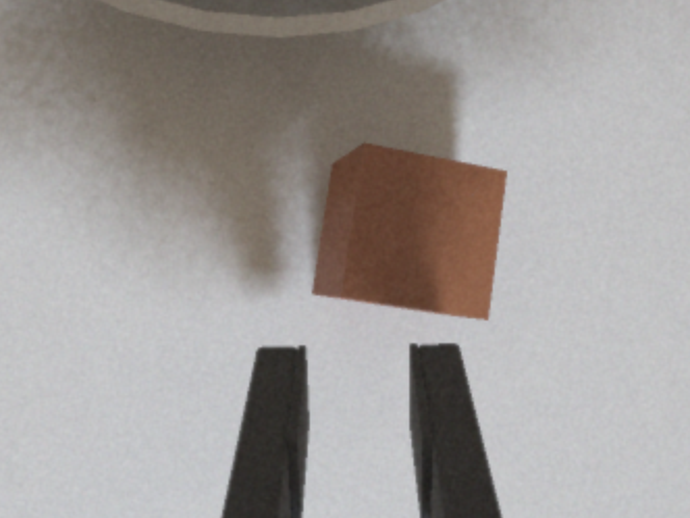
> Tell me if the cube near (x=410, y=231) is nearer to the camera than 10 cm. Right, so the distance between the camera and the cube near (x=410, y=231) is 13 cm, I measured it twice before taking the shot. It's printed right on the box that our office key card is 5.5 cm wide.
No
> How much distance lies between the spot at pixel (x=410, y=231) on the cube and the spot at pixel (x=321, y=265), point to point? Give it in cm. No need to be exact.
2 cm
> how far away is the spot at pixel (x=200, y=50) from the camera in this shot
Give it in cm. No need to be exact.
15 cm
